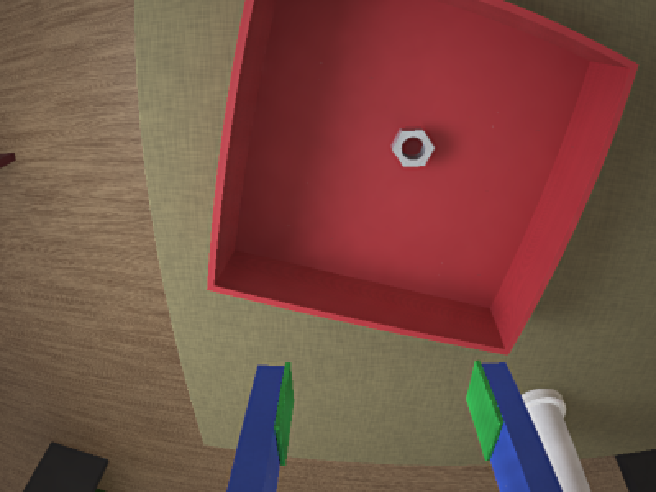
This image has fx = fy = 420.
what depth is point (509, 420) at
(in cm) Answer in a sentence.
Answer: Along the camera's viewing axis, point (509, 420) is 7.7 cm out.
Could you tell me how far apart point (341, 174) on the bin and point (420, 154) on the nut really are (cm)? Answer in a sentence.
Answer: Measured point to point, point (341, 174) on the bin and point (420, 154) on the nut are 7.5 cm apart.
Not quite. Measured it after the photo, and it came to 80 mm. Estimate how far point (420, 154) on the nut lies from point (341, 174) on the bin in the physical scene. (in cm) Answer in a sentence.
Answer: From point (341, 174) on the bin to point (420, 154) on the nut it is 8 cm.
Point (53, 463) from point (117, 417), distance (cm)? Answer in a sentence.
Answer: From point (53, 463) to point (117, 417) it is 83.9 cm.
